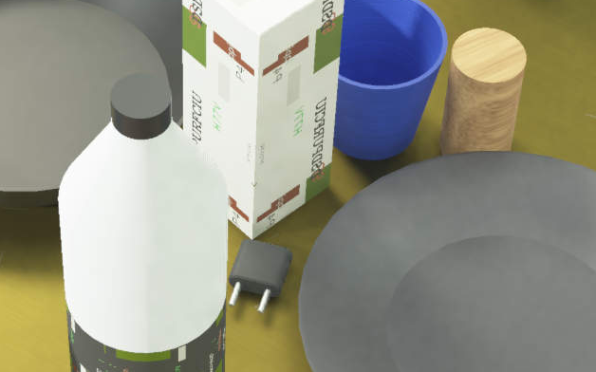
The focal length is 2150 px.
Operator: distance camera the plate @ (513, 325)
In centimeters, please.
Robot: 135
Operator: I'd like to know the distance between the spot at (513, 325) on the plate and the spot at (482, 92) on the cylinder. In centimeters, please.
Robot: 15
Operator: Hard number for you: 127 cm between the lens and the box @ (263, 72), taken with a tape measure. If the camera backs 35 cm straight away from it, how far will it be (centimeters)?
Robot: 162
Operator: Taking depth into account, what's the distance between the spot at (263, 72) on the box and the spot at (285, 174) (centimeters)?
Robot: 11
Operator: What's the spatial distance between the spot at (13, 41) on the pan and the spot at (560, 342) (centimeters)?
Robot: 44
